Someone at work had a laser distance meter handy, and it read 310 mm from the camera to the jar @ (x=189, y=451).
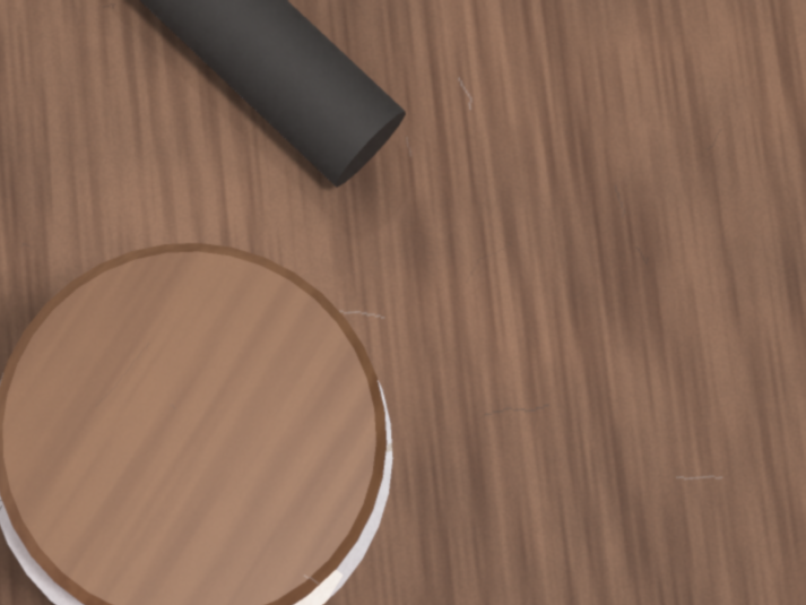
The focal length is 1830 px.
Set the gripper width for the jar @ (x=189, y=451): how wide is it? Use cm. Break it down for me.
Distance = 31.0 cm (your figure)
Edges: (44, 305), (332, 593)
Size in pixels = √((332 - 44)² + (593 - 305)²) = 407 px
True size = distance · size in pixels / focal length = 31.0 · 407 / 1830 = 6.9 cm
